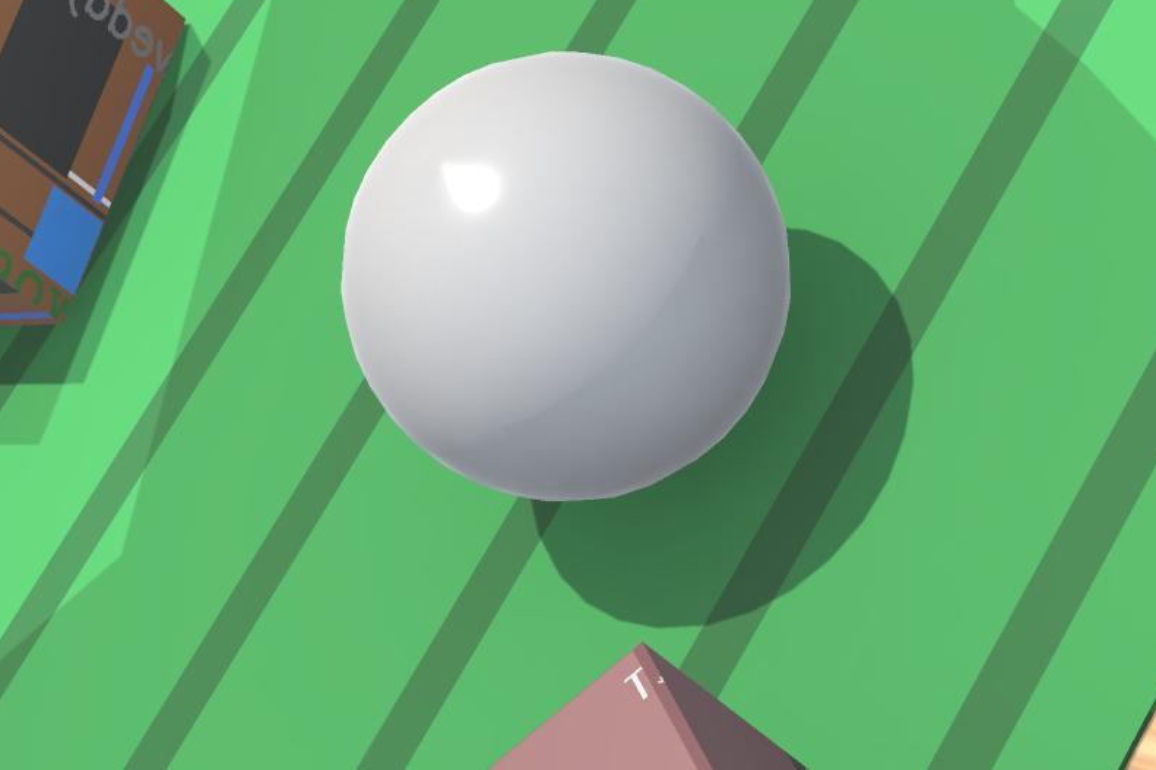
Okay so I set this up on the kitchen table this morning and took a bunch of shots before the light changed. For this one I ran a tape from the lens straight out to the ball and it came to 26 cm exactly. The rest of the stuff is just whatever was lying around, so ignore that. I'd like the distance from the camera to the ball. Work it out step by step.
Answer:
Depth = 26.0 cm (from the question)
Answer: 26.0 cm
